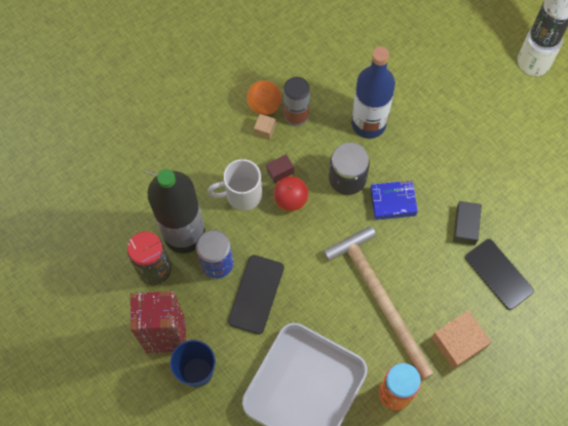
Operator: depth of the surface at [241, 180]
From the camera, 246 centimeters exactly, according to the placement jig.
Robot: 246 centimeters
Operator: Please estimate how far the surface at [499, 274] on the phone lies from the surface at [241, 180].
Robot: 68 centimeters
